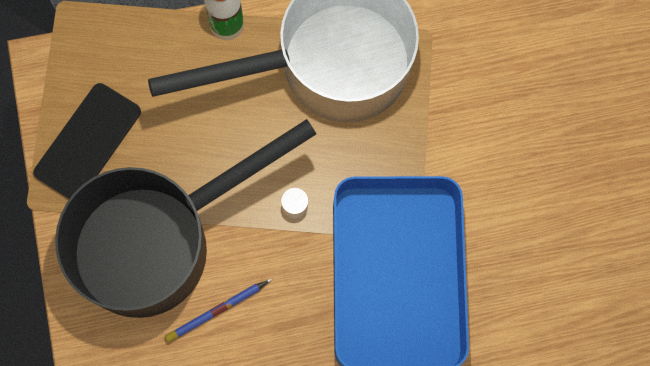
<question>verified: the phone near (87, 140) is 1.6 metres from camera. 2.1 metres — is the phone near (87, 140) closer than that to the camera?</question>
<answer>yes</answer>
